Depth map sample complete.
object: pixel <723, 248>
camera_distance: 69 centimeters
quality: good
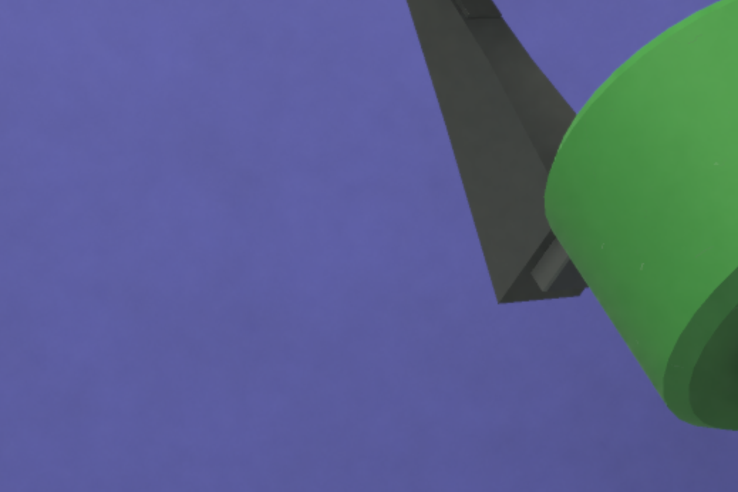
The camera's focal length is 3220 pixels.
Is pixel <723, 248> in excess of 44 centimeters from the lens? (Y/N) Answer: Y.
